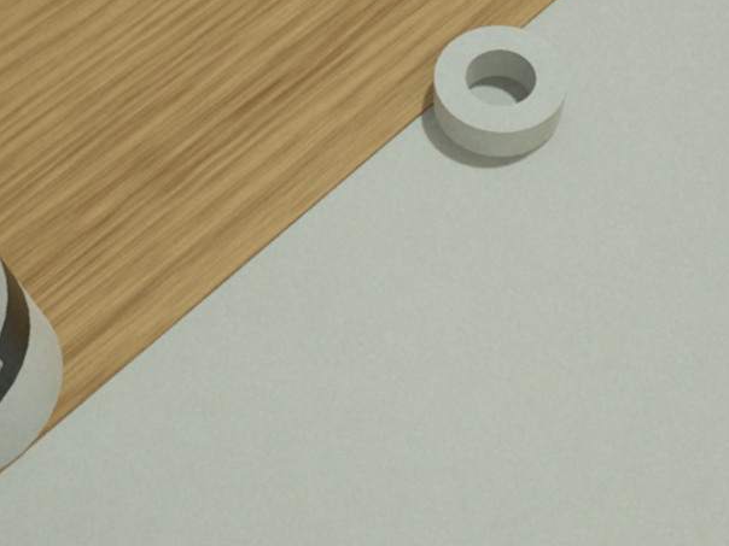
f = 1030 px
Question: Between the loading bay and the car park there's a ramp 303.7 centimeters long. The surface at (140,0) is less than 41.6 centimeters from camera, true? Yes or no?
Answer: No

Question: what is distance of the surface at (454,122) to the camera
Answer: ~45.9 centimeters

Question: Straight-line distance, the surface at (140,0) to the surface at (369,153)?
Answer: ~14.7 centimeters

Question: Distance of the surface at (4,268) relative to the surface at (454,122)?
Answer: ~19.9 centimeters

